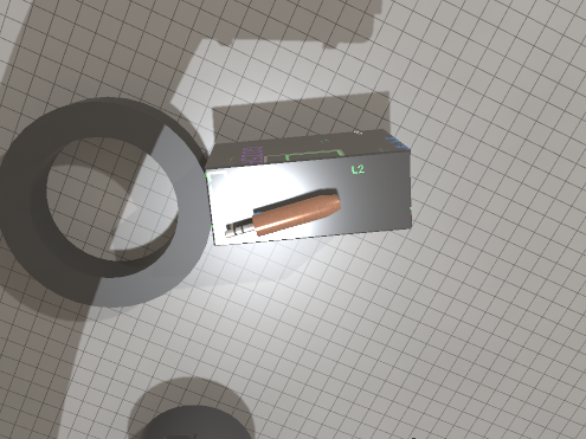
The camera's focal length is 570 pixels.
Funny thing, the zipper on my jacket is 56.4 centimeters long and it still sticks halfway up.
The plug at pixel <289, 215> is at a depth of 24.8 centimeters.
